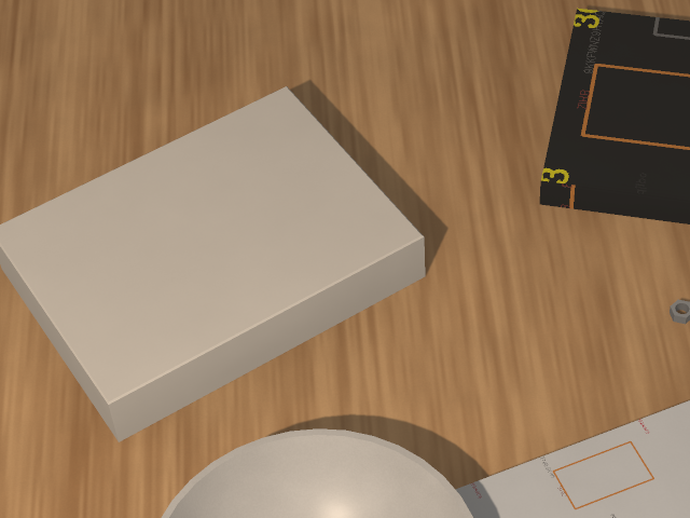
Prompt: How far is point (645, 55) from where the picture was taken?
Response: approx. 87.5 cm

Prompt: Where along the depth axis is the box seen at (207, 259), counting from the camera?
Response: approx. 78.3 cm

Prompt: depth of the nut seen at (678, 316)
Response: approx. 78 cm

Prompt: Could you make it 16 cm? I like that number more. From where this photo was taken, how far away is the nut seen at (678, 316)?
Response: approx. 78 cm

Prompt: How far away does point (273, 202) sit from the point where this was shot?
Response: approx. 80.4 cm

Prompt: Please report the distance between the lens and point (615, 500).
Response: approx. 71.1 cm

